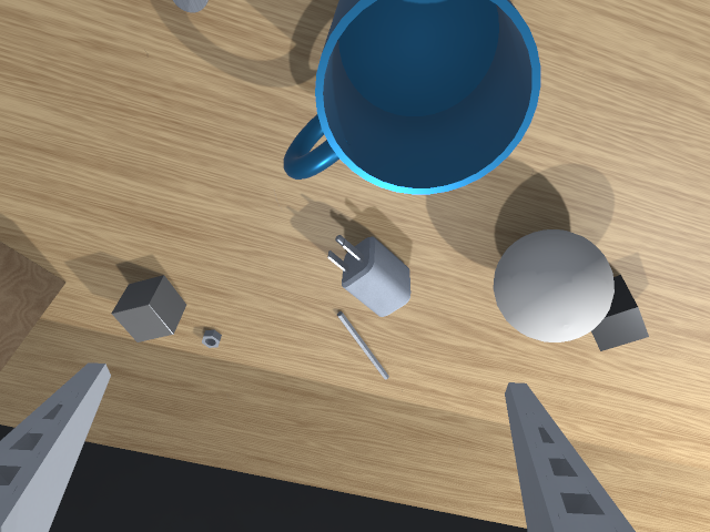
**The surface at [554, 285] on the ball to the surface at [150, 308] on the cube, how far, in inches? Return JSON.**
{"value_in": 9.9}

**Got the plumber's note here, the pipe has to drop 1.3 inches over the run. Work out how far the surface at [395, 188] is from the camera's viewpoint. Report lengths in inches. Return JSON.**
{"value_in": 8.5}

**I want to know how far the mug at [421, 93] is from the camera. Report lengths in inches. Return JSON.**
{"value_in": 10.4}

